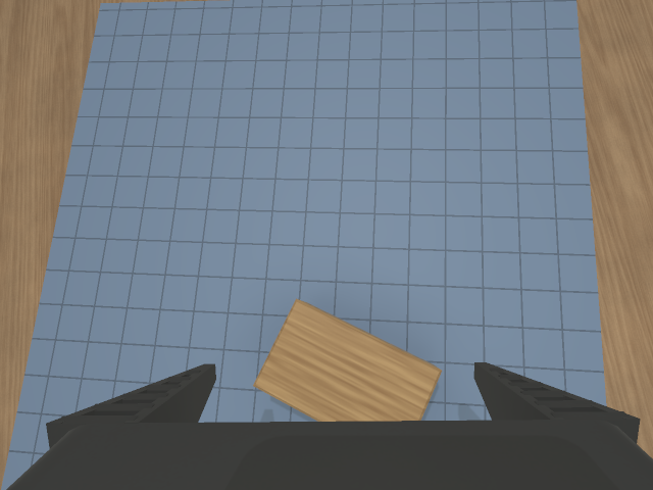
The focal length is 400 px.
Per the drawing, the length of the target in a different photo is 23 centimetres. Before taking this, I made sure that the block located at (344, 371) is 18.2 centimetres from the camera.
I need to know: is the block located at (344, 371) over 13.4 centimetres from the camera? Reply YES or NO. YES.
